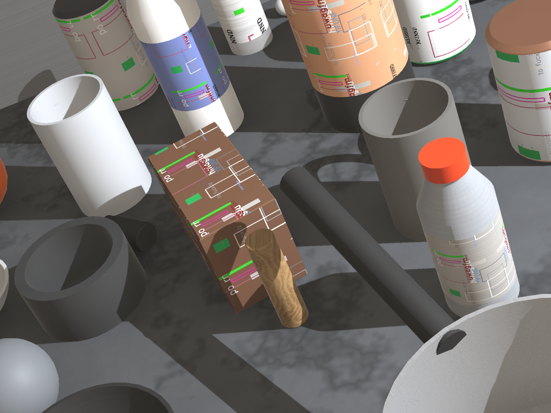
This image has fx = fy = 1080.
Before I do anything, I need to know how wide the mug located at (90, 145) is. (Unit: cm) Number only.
6.9

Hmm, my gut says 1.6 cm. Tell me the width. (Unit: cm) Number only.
6.9

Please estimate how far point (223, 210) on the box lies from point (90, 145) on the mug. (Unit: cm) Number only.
18.6

